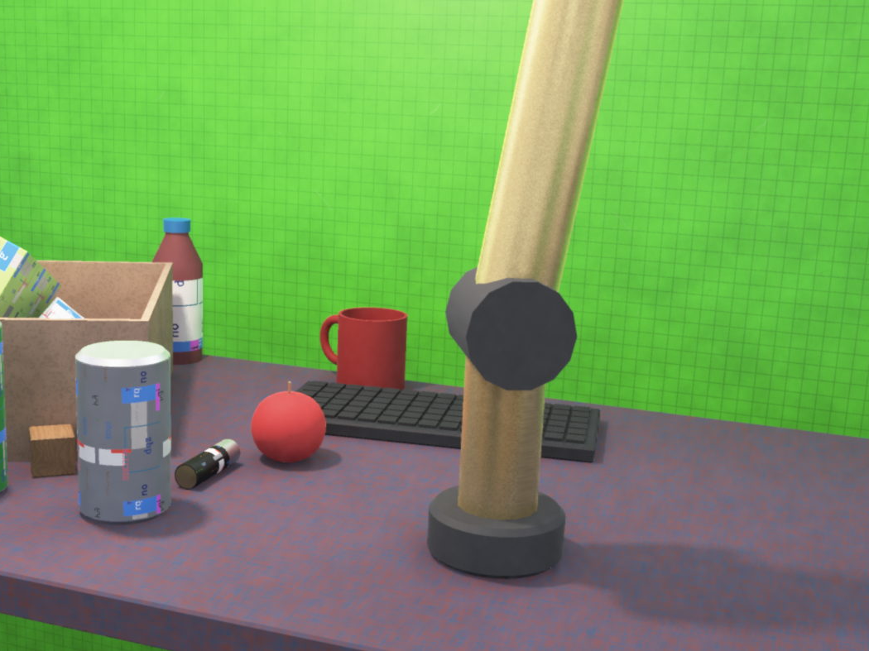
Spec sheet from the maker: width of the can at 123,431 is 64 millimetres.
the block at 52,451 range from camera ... 874 millimetres.
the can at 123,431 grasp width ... 64 millimetres.
